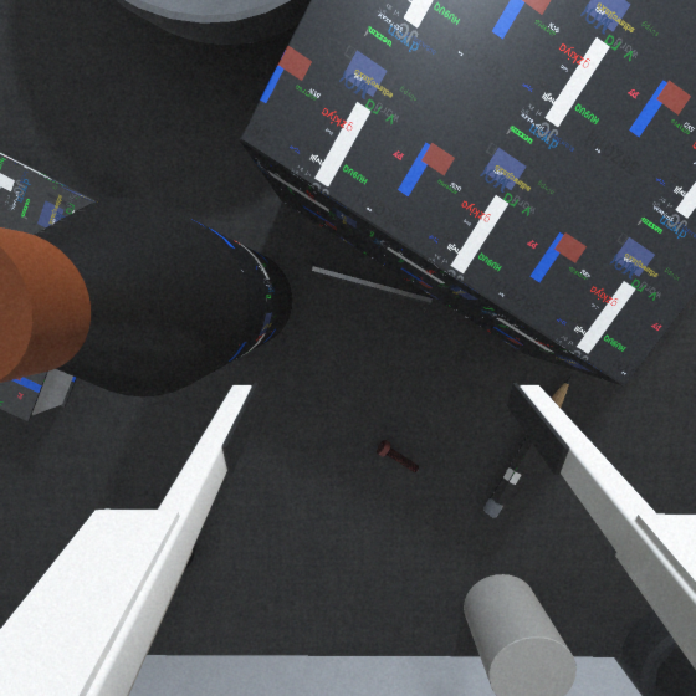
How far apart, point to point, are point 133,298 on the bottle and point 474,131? Straight line: 13.3 cm.
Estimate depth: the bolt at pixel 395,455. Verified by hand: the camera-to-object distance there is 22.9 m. It looks closer to 22.9 cm, so I'd double-check that 22.9 m.
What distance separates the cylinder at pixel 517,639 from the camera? It's roughly 20.7 cm from the lens.
